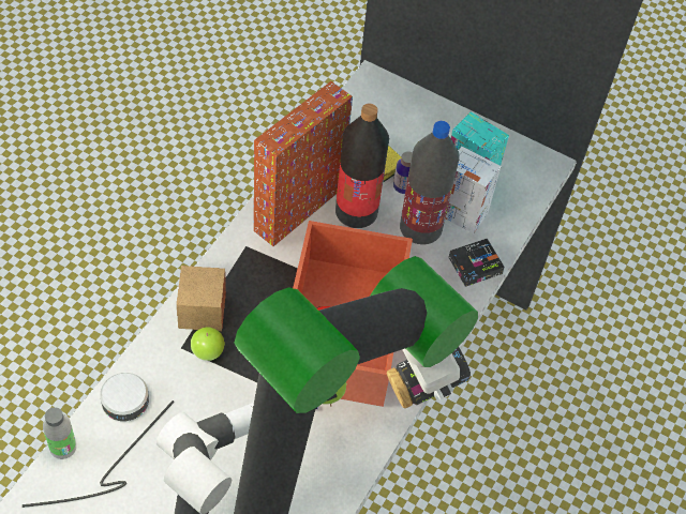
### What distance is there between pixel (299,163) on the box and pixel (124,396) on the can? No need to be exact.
0.5 m

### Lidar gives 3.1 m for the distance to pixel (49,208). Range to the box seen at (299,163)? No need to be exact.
2.2 m

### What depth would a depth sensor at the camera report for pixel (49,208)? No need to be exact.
3.1 m

